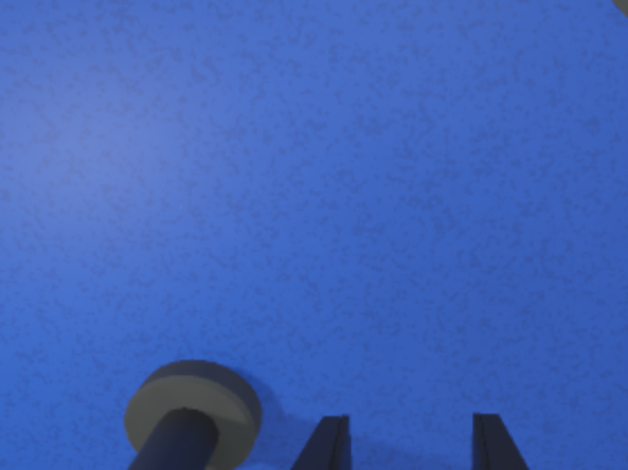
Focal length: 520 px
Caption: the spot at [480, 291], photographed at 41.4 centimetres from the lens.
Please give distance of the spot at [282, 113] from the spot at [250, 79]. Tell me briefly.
3.2 centimetres
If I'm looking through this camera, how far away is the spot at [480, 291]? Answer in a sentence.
No need to estimate: it's 41.4 centimetres.
